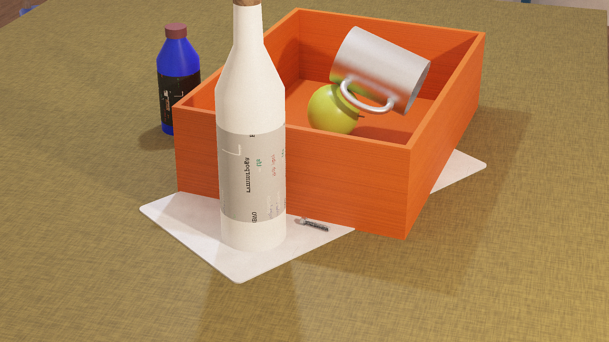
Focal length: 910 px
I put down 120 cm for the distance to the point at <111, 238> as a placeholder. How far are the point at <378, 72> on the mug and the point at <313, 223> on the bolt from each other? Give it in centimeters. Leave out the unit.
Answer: 24.8
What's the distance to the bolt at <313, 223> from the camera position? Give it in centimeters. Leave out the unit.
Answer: 107.7
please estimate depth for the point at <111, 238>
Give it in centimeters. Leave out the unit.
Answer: 106.4
